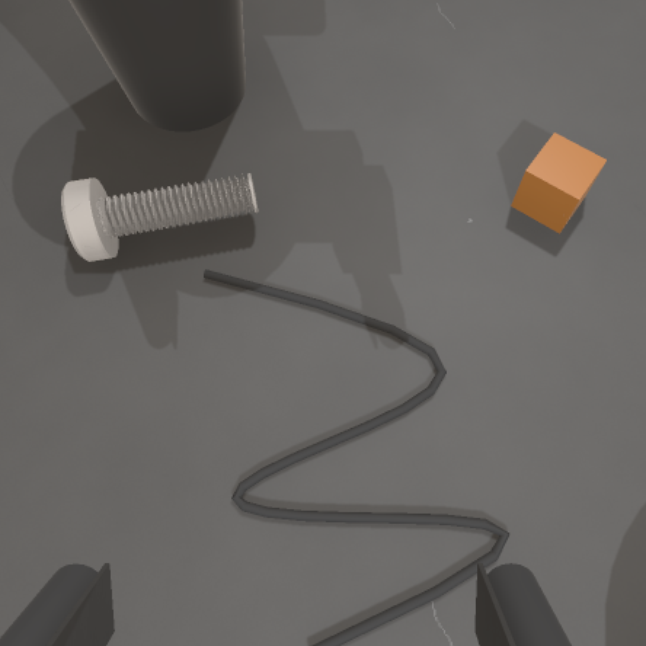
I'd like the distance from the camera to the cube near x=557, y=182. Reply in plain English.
The depth of the cube near x=557, y=182 is 0.229 m.

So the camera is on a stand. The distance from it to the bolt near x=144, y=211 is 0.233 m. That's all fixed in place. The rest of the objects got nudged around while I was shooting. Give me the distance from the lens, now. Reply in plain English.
The depth of the bolt near x=144, y=211 is 0.233 m.

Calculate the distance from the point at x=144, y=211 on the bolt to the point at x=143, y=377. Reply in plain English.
Between the point at x=144, y=211 on the bolt and the point at x=143, y=377, the distance is 0.062 m.

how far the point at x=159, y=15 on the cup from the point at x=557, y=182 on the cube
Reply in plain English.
A string stretched from the point at x=159, y=15 on the cup to the point at x=557, y=182 on the cube would measure 0.155 m.

